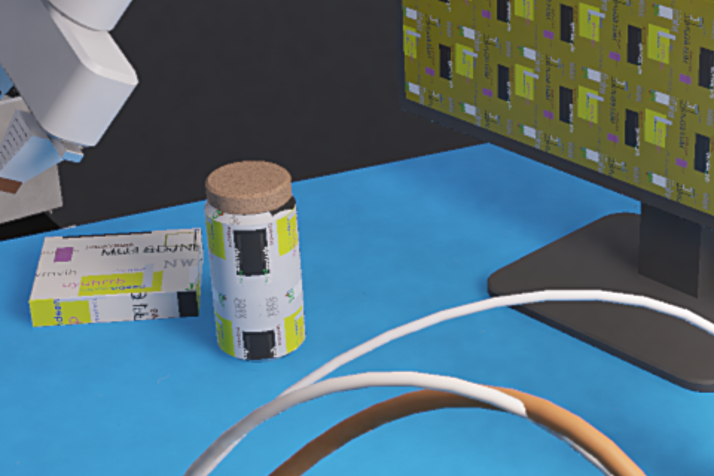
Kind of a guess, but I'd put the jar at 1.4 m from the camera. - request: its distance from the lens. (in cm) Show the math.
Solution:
True size ≈ 13.7 cm
Edges: (245, 161), (265, 362)
Size in the image = √((265 − 245)² + (362 − 161)²) = 202 px
Focal length ≈ 1730 px
Distance from the camera = focal length × true size / size in the image = 1730 × 13.7 / 202 = 117.3 cm
